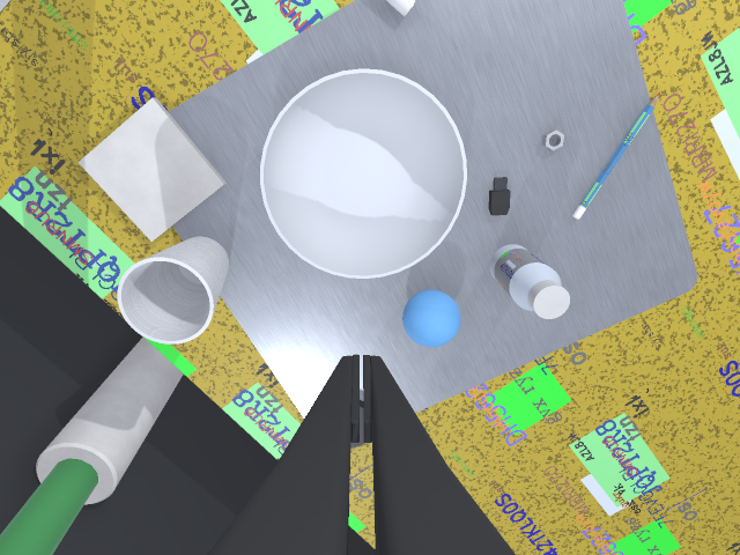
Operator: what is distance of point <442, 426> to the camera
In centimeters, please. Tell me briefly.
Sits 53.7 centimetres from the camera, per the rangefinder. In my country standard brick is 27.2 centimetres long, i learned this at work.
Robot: The distance from the camera to point <442, 426> is 53.7 centimetres.
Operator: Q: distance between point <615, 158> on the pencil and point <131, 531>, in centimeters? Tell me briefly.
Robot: The 3D distance between point <615, 158> on the pencil and point <131, 531> comes to 70.4 centimetres.
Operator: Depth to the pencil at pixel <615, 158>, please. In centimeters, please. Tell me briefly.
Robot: The pencil at pixel <615, 158> is at a depth of 43.3 centimetres.
